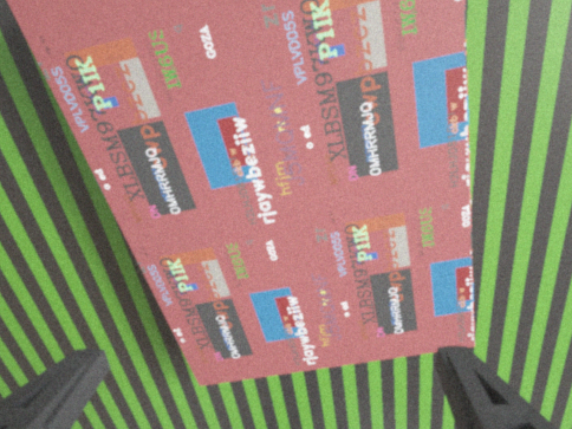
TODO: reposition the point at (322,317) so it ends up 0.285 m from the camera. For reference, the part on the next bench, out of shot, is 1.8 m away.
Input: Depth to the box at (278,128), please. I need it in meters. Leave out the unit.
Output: 0.141
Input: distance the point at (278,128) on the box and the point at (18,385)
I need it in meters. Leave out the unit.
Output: 0.249
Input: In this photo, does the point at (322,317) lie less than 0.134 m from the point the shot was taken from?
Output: No
